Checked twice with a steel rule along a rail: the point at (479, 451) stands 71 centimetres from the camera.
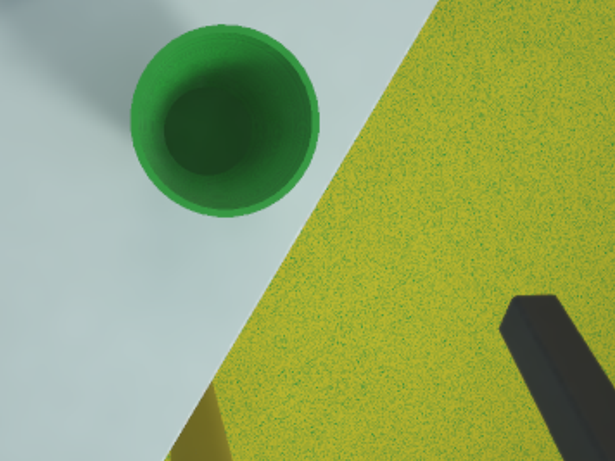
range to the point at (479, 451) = 71 centimetres
